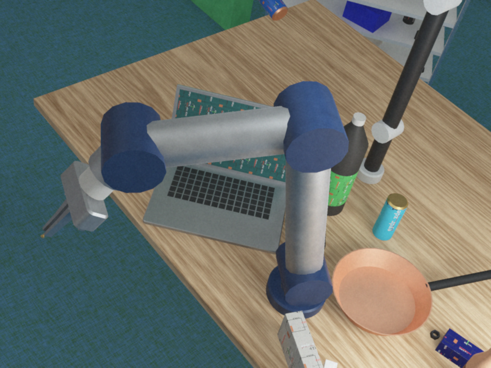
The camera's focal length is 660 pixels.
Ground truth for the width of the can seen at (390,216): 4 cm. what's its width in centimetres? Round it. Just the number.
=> 4
